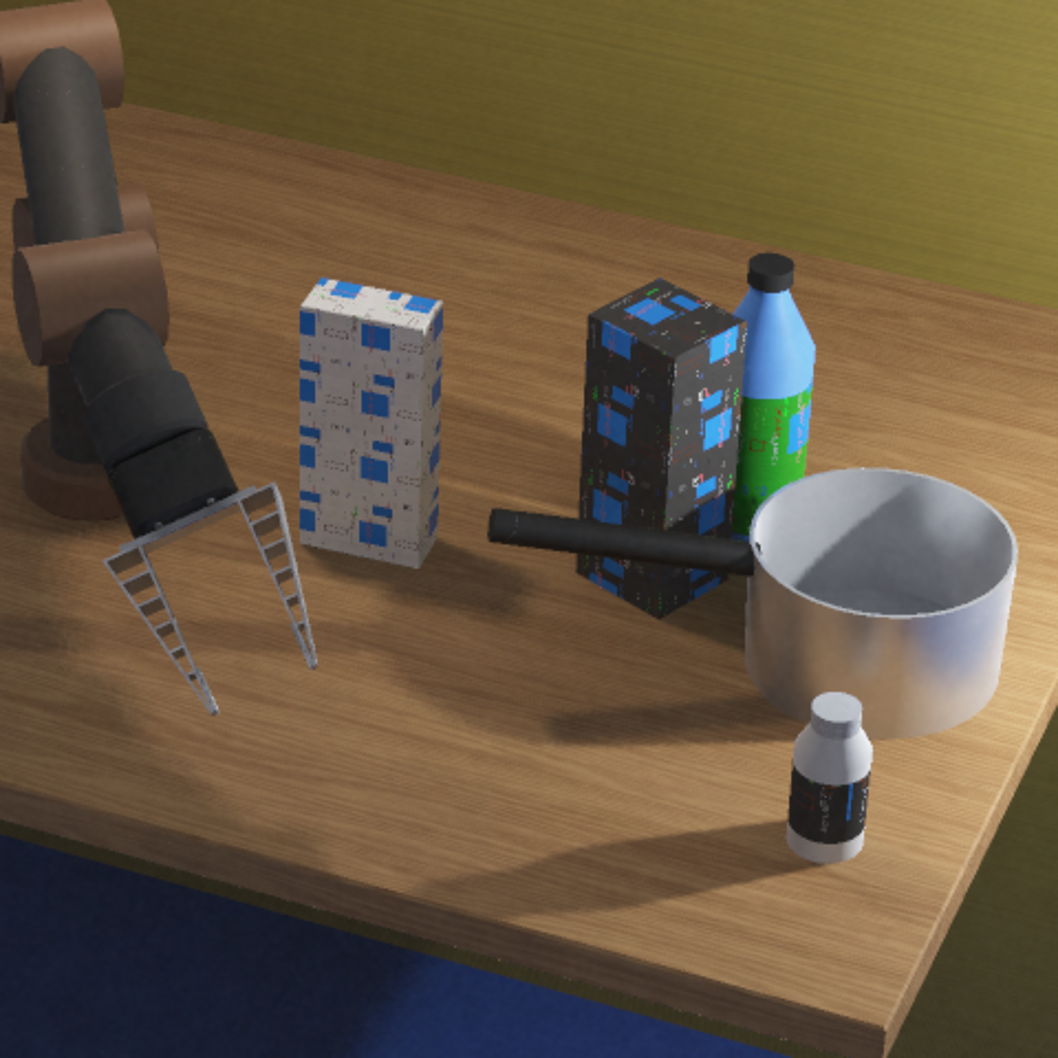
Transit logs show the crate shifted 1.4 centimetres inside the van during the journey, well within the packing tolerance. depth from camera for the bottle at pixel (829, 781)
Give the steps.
True span: about 4.5 cm
Endpoints: (791, 774), (866, 781)
Span in pixels = sqrt((866 - 791)^2 + (781 - 774)^2) = 75 px
Focal length: about 3950 px
Depth = focal length * true span / span in pixels = 3950 * 4.5 / 75 = 237.0 cm
